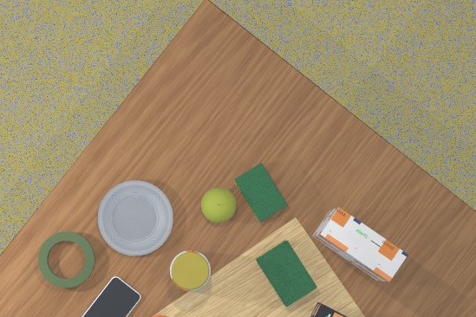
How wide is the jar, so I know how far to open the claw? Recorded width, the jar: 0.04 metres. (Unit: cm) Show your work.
Physical span ≈ 4.0 cm (your figure)
So the width is 4.0 cm.
